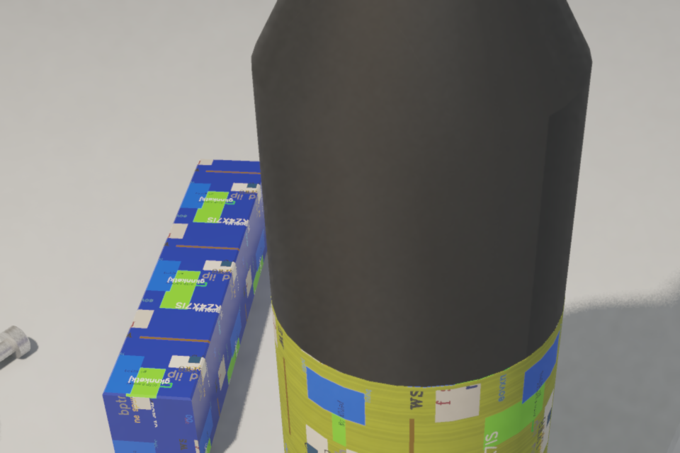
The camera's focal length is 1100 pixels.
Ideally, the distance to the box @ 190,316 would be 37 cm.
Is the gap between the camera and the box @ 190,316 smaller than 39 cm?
No.
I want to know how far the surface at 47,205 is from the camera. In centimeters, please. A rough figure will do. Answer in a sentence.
The distance from the camera to the surface at 47,205 is 65 cm.
